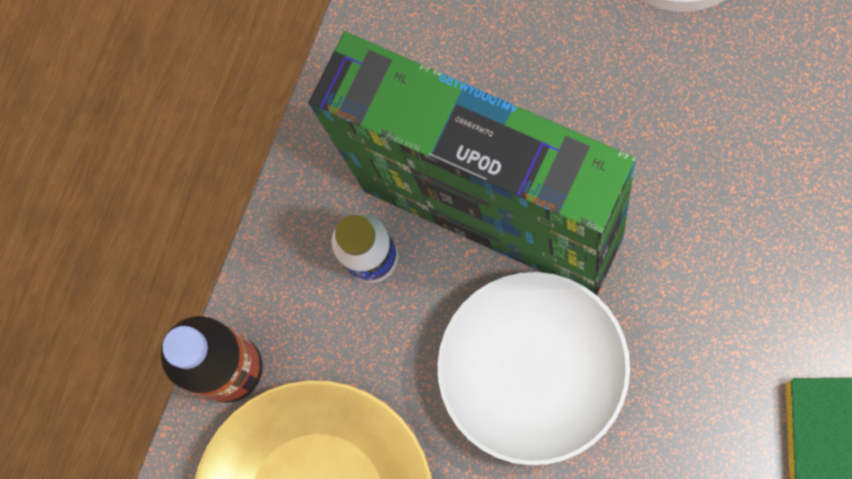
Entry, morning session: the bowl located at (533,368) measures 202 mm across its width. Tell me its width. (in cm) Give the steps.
Actual size ~ 20.2 cm (from the question)
No estimate is needed, so the answer is 20.2 cm.
